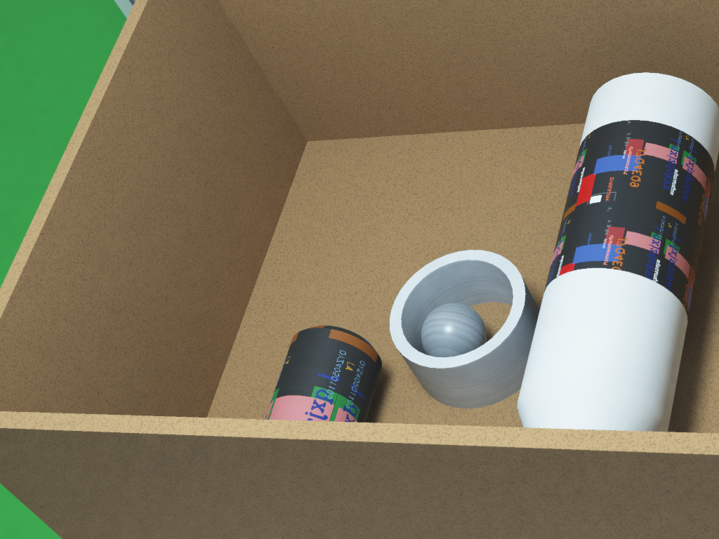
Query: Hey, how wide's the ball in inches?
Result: 1.6 inches.
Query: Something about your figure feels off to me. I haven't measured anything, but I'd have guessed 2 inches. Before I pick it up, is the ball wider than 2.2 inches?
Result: No.
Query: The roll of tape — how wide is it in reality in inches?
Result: 3.5 inches.
